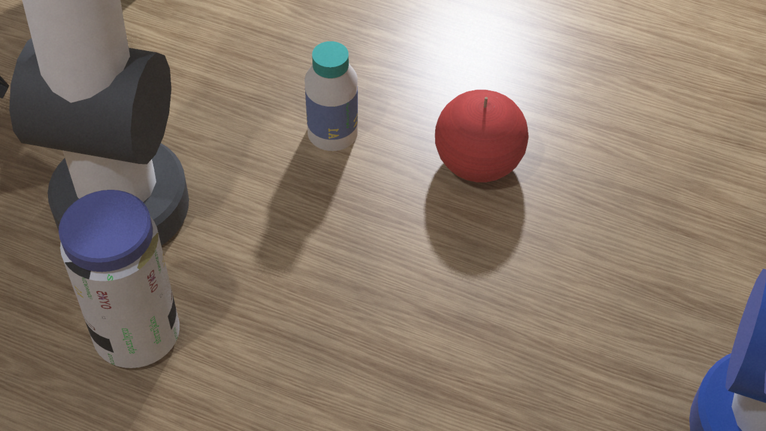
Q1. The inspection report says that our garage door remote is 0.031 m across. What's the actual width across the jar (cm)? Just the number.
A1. 6.4

